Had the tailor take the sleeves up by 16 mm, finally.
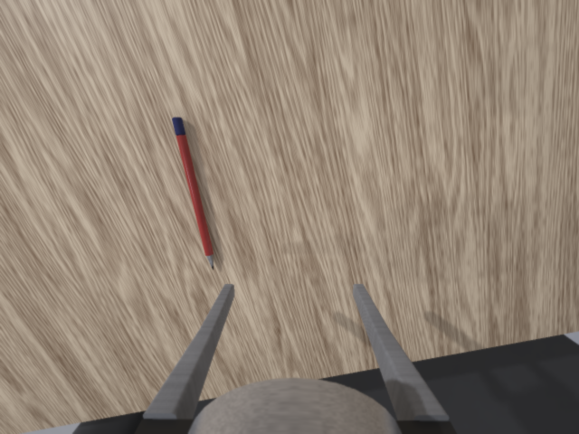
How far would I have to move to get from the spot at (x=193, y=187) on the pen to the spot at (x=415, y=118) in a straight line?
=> Approx. 193 mm
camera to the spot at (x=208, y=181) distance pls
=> Approx. 203 mm
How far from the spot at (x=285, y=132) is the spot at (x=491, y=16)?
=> Approx. 168 mm
